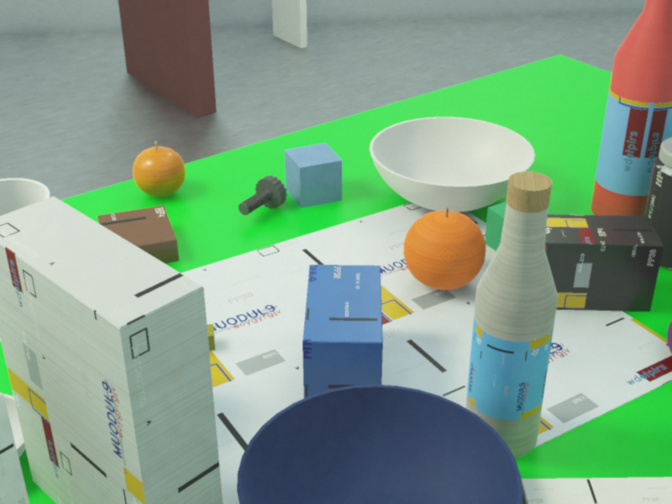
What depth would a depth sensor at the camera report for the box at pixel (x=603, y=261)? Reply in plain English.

Somewhere near 88.9 cm.

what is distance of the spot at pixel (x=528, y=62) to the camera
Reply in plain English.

That's 352.7 cm.

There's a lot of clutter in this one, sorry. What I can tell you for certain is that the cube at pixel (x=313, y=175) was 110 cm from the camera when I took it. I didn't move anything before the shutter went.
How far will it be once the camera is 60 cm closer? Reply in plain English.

Going by the figure you gave, it's 50 cm.

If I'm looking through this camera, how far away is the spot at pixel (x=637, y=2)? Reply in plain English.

411 cm.

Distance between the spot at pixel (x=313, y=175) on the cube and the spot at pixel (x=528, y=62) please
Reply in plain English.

266.1 cm

